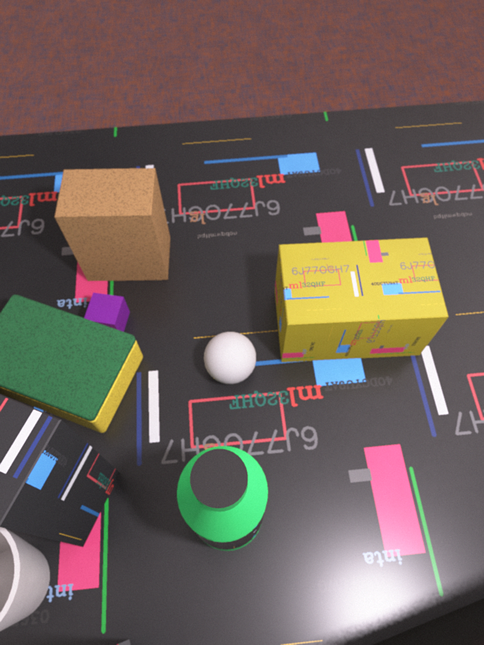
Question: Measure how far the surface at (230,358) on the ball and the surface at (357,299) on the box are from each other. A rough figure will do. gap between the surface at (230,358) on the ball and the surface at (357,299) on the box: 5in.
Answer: 5in.

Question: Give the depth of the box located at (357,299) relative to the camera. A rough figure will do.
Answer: 18in.

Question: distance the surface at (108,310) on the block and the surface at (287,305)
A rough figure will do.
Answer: 7in.

